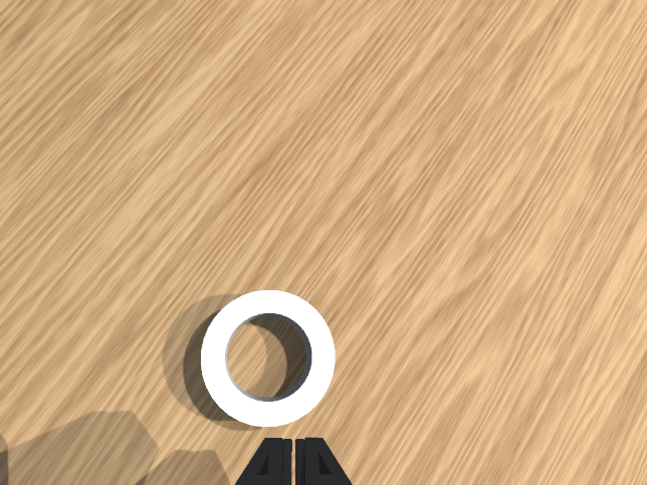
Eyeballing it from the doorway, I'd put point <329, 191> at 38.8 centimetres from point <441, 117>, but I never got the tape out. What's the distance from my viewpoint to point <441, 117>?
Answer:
23.6 centimetres
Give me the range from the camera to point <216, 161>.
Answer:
21.5 centimetres
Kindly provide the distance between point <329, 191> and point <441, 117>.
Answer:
6.6 centimetres
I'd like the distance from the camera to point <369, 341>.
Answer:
20.7 centimetres
